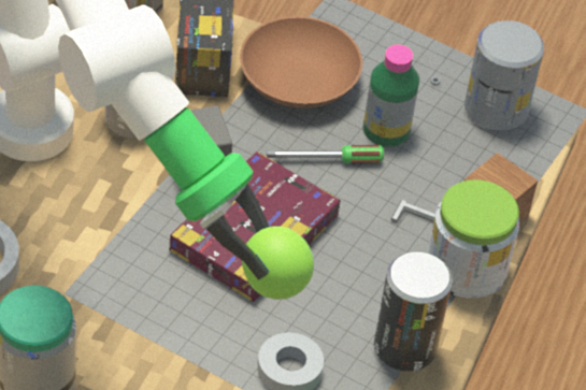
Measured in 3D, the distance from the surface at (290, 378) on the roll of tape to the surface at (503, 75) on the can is 45 cm.
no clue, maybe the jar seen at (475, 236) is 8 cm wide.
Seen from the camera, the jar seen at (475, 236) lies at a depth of 217 cm.
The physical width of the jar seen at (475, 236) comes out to 9 cm.
